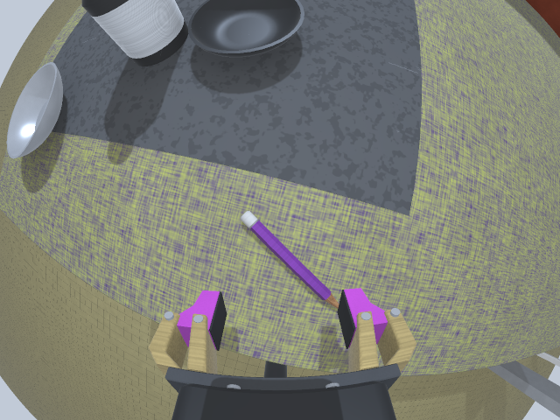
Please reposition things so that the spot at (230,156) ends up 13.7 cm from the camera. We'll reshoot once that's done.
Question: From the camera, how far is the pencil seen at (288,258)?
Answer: Approx. 14.9 cm

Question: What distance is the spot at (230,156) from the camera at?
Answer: Approx. 16.1 cm

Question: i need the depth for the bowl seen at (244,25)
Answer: Approx. 16.2 cm

